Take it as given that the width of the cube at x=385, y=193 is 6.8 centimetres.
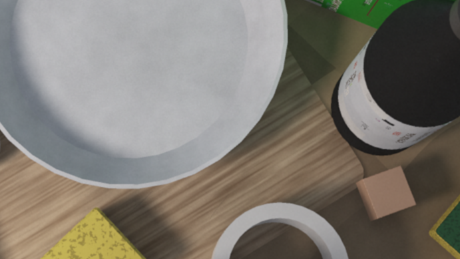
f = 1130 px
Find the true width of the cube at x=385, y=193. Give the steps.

Physical size = 6.8 cm (from the question)
Answer: 6.8 cm
